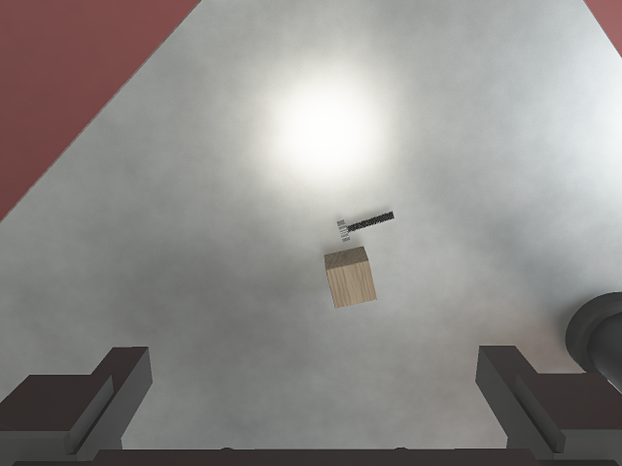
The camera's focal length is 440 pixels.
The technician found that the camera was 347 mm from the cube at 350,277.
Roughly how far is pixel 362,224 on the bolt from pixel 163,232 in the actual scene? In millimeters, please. 165 mm.
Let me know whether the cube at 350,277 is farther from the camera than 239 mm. Yes.
